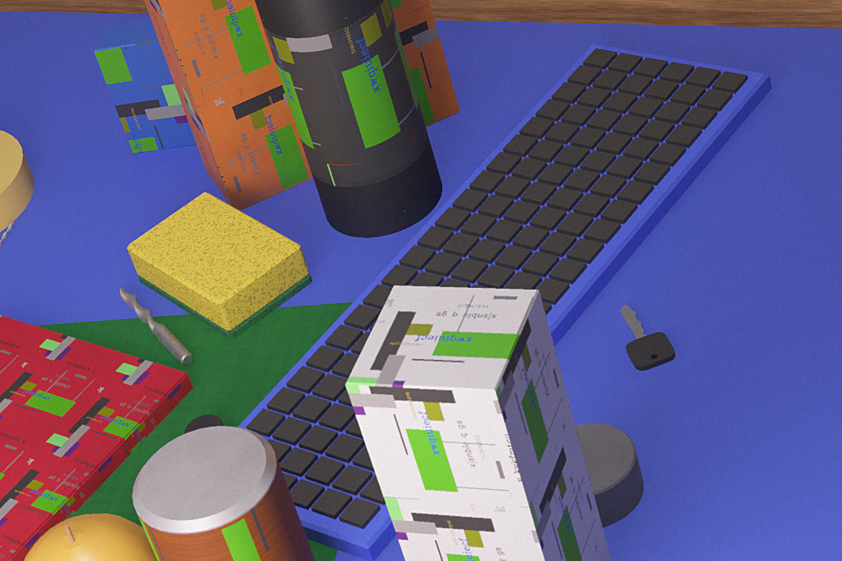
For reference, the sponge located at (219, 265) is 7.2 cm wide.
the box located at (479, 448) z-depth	106.6 cm
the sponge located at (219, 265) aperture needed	7.2 cm
